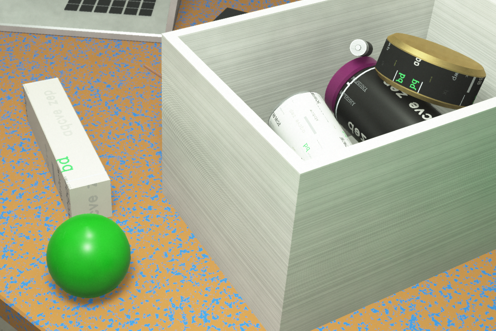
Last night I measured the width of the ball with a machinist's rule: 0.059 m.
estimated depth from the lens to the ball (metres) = 0.544
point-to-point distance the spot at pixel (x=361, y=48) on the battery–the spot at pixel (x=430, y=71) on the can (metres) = 0.069
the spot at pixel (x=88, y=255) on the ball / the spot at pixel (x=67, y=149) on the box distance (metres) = 0.137
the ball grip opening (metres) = 0.059
